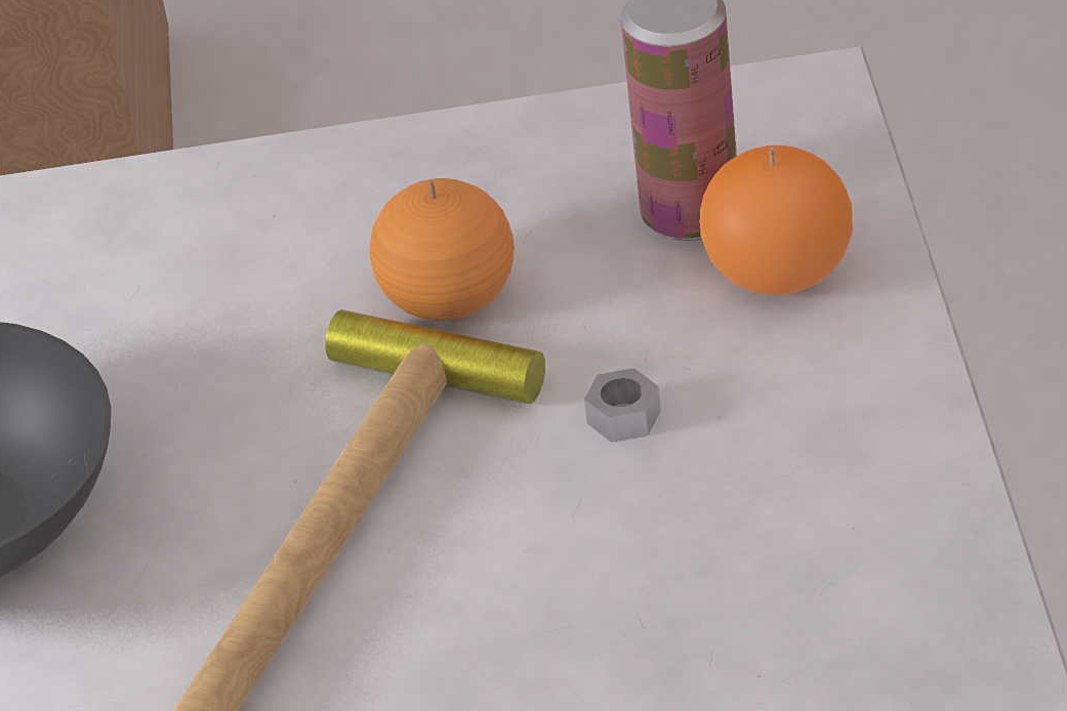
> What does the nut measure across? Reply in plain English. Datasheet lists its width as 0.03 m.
Based on your figure, 0.03 m.
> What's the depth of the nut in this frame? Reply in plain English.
The camera is 1.27 m from the nut.
